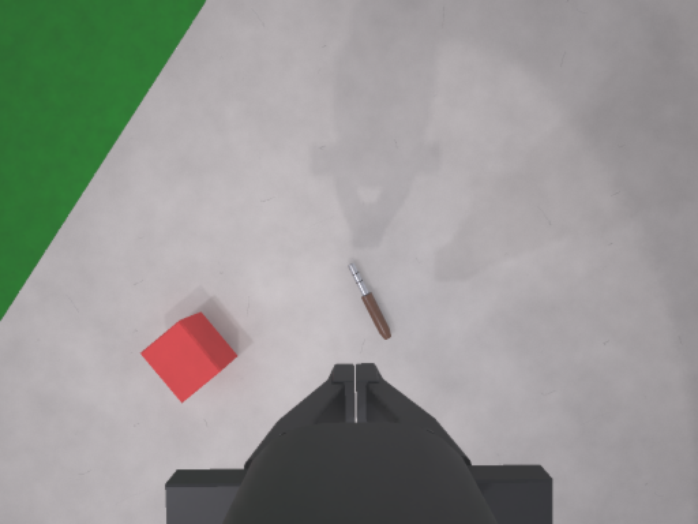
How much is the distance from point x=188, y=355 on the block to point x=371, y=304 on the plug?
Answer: 14.9 centimetres.
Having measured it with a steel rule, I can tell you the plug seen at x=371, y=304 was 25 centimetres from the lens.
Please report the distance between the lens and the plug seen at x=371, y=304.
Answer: 25 centimetres.
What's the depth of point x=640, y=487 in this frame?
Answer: 26.1 centimetres.
